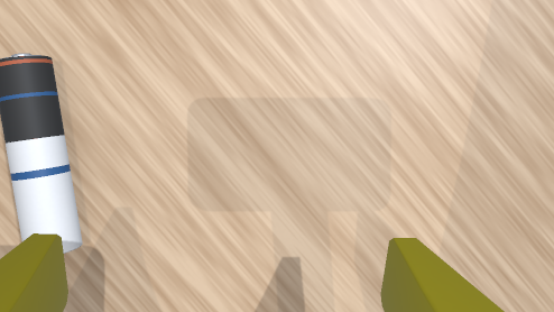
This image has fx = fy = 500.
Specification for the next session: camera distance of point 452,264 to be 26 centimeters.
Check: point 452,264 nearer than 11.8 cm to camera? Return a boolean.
false

